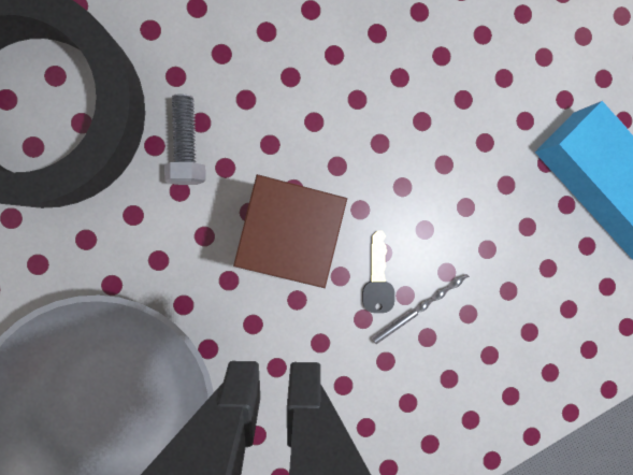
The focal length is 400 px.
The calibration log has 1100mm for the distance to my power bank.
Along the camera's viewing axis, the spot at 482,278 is 244mm out.
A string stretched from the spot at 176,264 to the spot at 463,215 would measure 170mm.
